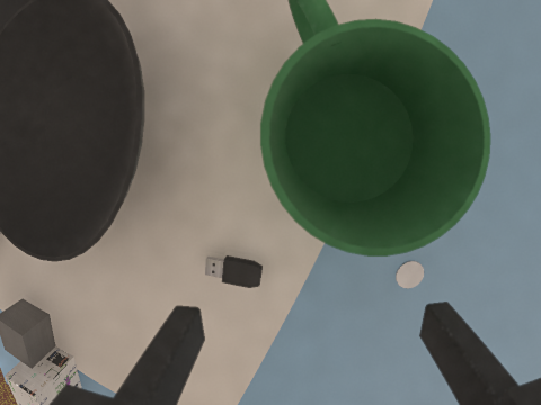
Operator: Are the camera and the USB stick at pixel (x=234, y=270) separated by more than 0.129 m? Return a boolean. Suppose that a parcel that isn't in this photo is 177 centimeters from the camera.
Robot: True.
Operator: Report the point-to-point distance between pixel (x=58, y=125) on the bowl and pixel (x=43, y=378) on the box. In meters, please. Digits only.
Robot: 0.224
